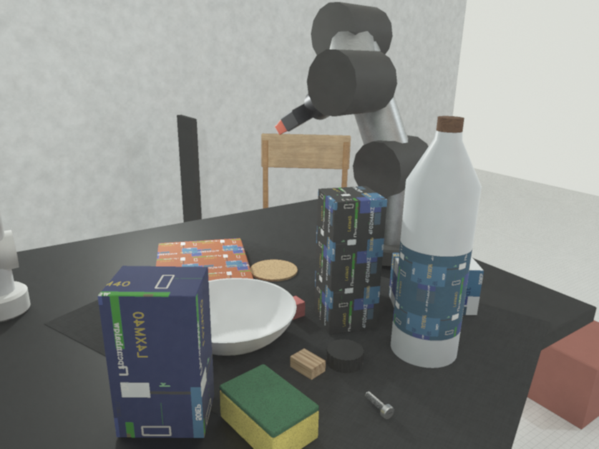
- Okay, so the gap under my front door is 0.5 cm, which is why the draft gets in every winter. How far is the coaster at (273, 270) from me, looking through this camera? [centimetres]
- Looks like 88 cm.
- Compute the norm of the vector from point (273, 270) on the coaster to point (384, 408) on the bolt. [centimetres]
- Approximately 40.1 cm.
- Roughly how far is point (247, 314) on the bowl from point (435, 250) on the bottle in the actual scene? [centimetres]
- About 30.4 cm apart.
